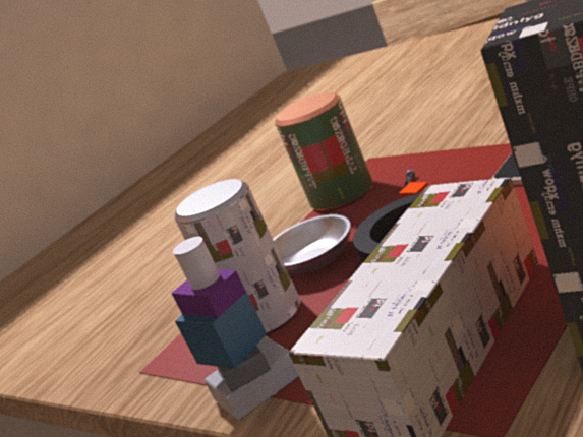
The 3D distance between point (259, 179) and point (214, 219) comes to 422 millimeters.
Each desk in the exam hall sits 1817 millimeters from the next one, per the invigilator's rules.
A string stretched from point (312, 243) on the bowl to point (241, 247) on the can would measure 158 millimeters.
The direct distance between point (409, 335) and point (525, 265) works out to 165 millimeters.
